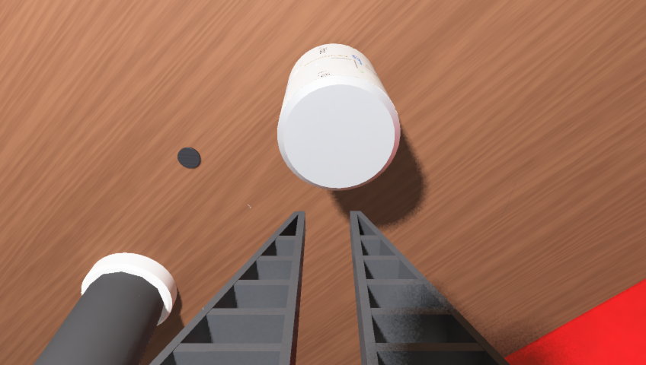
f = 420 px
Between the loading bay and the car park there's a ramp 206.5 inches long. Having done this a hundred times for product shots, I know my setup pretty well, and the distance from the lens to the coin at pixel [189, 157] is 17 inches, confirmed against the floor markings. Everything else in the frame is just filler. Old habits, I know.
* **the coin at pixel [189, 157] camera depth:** 17 inches.
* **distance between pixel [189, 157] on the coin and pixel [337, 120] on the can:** 8.3 inches.
